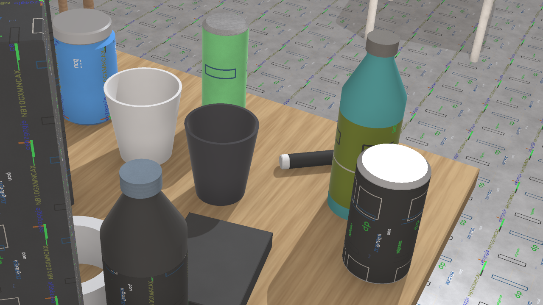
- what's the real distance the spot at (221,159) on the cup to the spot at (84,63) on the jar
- ~8.5 inches
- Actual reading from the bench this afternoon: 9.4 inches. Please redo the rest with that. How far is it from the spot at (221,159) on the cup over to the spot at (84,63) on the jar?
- 9.4 inches
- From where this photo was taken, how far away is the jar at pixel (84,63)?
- ~36.3 inches
